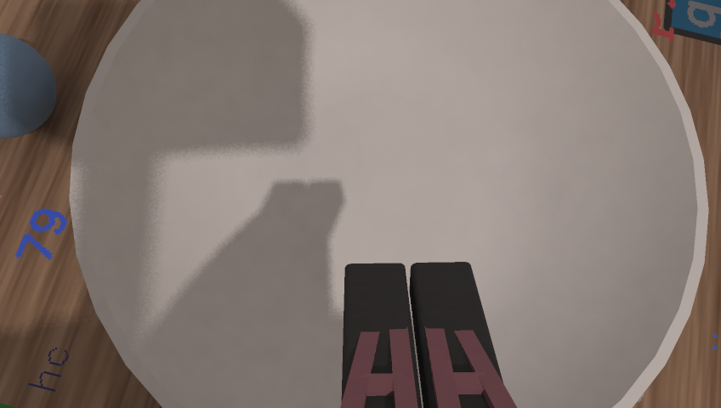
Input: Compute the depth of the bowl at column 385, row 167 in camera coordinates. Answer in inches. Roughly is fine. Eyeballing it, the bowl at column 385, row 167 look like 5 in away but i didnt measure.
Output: 7 in
